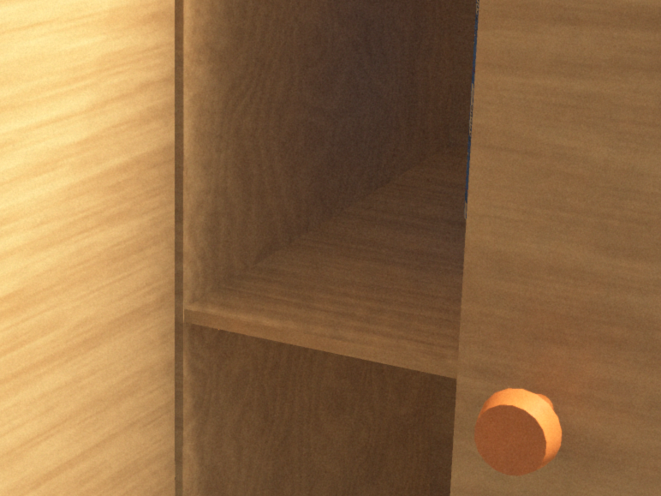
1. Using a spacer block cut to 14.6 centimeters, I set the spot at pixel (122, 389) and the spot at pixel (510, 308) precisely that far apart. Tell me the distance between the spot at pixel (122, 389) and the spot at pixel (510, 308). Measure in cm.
14.6 centimeters
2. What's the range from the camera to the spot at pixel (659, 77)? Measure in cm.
50.7 centimeters
